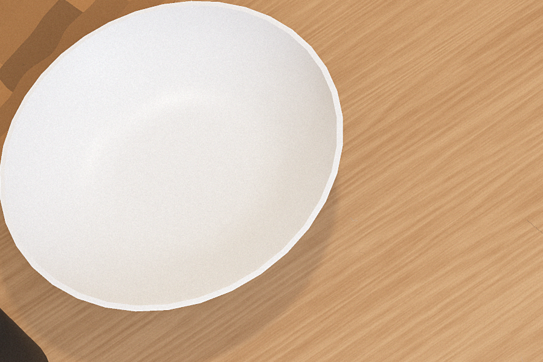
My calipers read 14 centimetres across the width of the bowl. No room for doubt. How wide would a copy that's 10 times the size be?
140 centimetres
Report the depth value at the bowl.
49 centimetres
